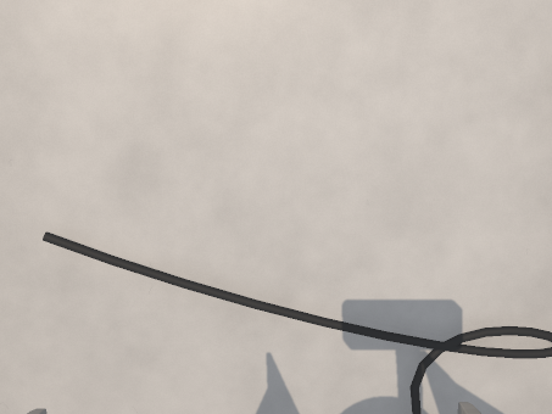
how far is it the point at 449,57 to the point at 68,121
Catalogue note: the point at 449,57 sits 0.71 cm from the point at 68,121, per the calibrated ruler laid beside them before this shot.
I think there's been a mix-up: it looks like 23.2 cm, not 0.71 cm.

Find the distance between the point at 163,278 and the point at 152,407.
9.7 cm.

